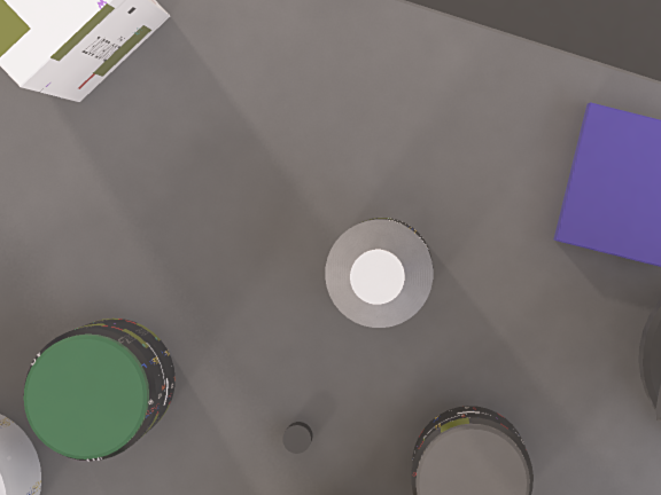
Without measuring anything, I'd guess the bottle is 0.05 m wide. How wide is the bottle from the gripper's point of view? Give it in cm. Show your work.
Distance from the camera ≈ 133.9 cm
Opposite edges: (325, 272), (432, 272)
Apparent size = 432 - 325 = 107 px
Focal length ≈ 2350 px
Physical size = distance from the camera × apparent size / focal length = 133.9 × 107 / 2350 = 6.1 cm
